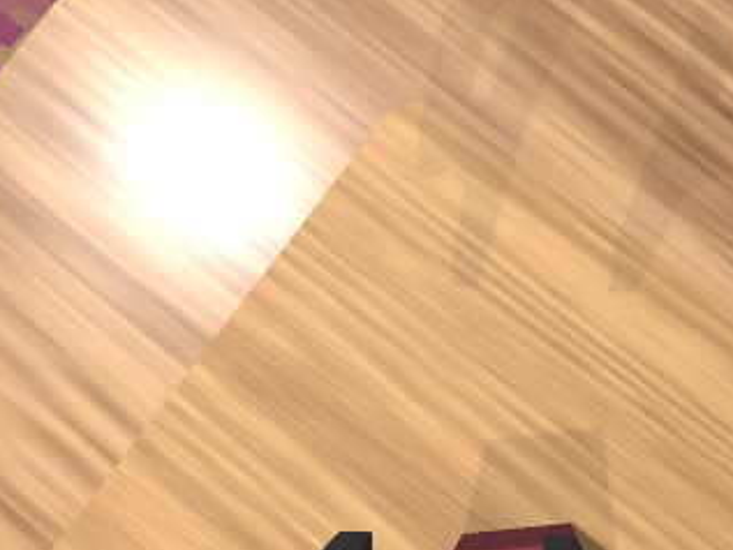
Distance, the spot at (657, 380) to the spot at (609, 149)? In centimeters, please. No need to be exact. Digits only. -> 7
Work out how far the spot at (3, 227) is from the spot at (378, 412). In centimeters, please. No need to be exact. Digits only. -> 13
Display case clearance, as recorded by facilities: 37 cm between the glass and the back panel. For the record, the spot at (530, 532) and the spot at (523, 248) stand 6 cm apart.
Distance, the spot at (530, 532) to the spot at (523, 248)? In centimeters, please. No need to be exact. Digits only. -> 6
